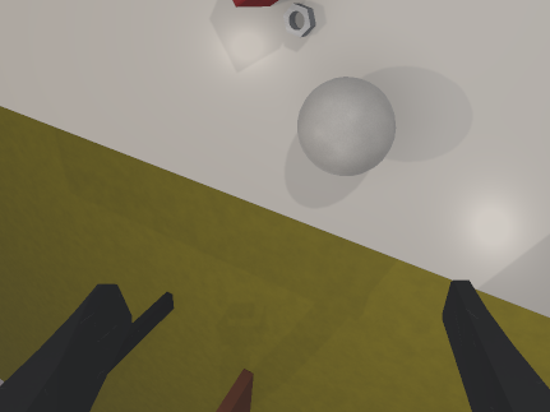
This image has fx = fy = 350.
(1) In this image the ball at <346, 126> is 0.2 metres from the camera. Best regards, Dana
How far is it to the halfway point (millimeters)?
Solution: 100
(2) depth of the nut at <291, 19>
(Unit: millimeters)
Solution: 242
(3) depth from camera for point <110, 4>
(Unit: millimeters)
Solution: 325
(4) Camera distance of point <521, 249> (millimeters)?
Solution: 245
